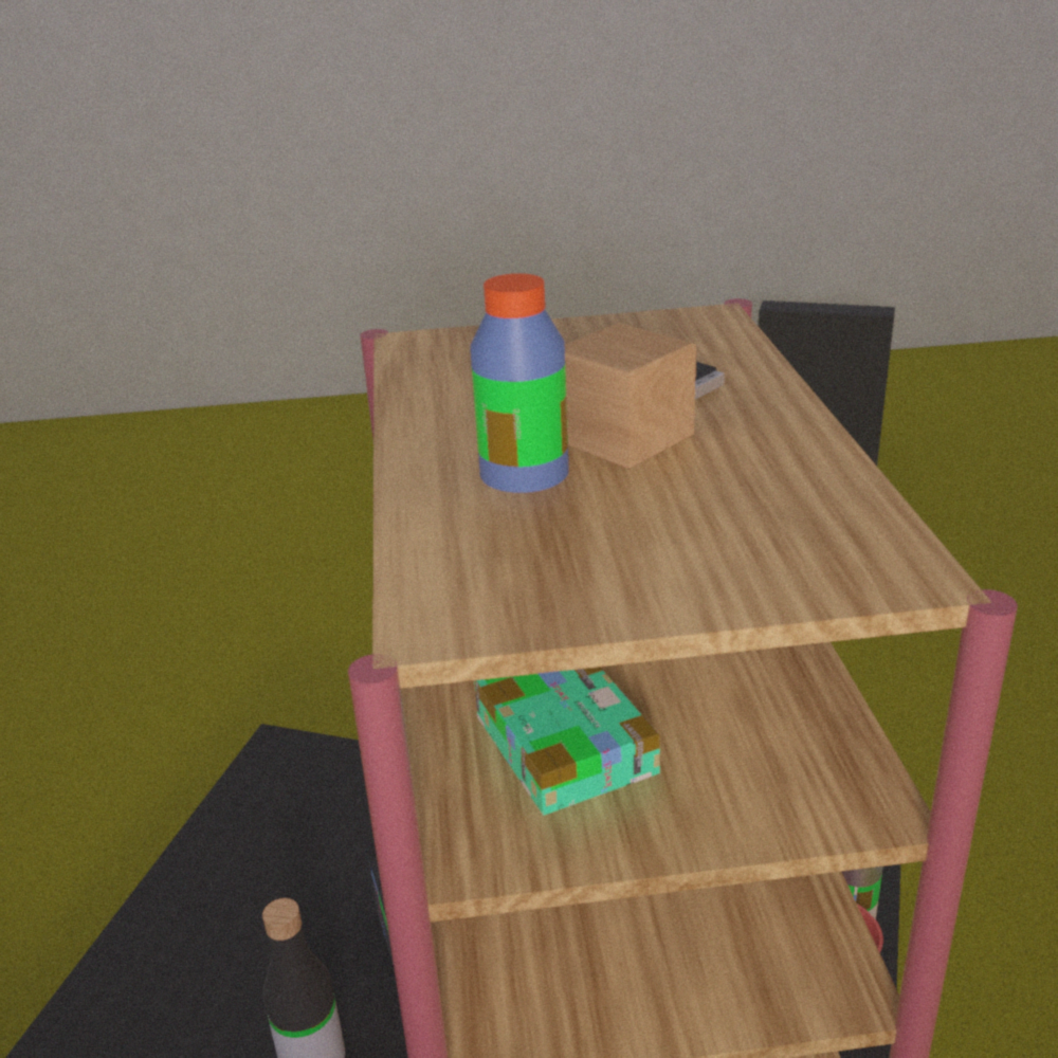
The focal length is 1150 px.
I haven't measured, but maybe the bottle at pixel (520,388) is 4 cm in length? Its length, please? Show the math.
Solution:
Distance ≈ 58.3 cm
Edge pixels: (512, 274), (527, 491)
Apparent span = √((527 − 512)² + (491 − 274)²) = 218 px
Actual span = distance × apparent span ÷ focal length = 58.3 × 218 ÷ 1150 = 11.1 cm
